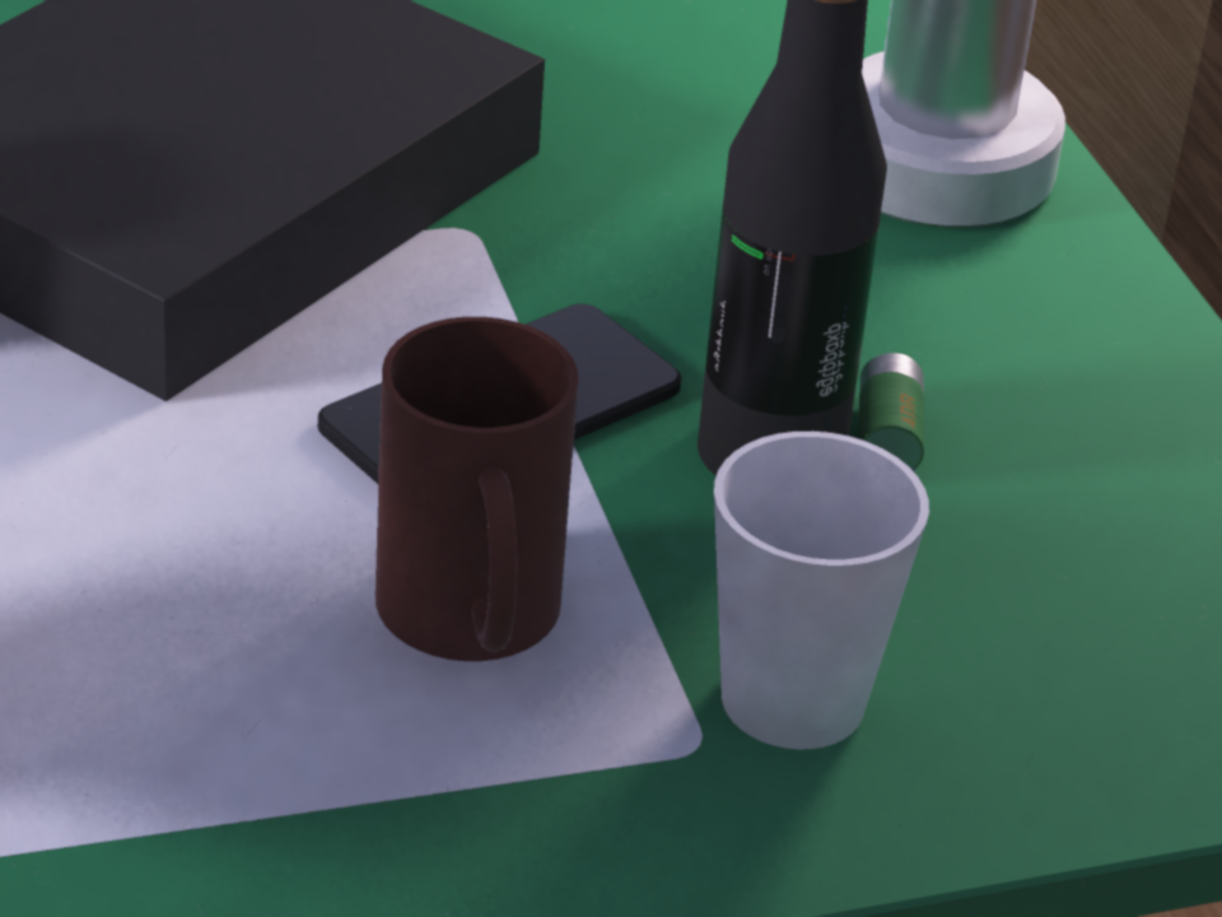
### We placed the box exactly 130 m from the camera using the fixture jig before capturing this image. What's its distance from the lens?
Roughly 134.8 centimeters. The 130 m figure must have the wrong number or unit.

